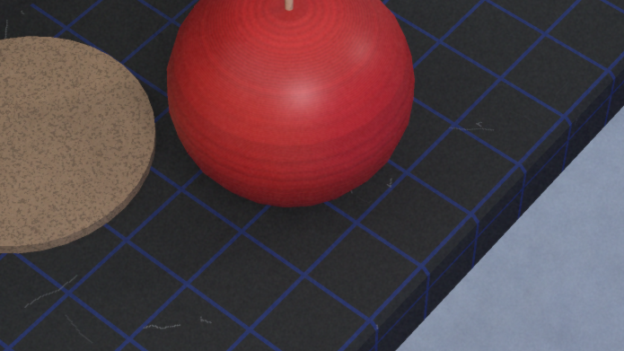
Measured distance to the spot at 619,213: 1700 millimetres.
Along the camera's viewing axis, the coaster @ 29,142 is 596 millimetres out.
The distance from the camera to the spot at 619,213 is 1700 millimetres.
